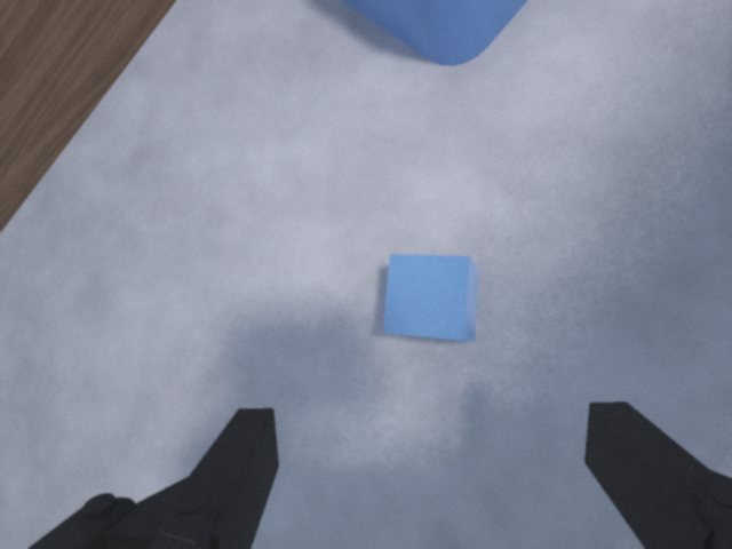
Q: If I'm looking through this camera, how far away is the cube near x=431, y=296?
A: 19.9 cm.
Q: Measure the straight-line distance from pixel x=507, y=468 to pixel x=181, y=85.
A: 32.6 cm.
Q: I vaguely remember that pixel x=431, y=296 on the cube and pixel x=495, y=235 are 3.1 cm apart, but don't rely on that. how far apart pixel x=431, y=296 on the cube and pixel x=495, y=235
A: 5.7 cm.
